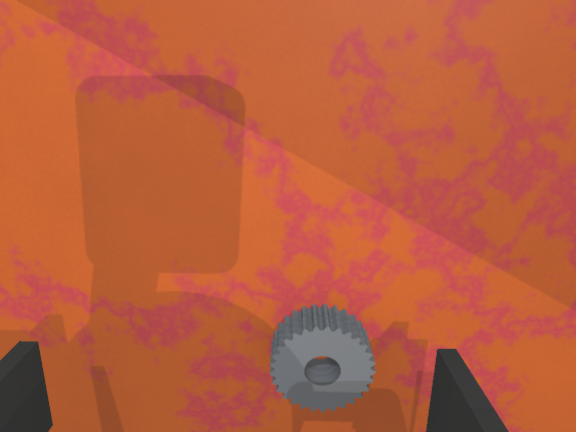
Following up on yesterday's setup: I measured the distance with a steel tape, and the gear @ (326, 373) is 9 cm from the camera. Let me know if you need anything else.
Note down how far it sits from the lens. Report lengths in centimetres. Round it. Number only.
9
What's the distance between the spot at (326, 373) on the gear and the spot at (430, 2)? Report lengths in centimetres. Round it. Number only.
7
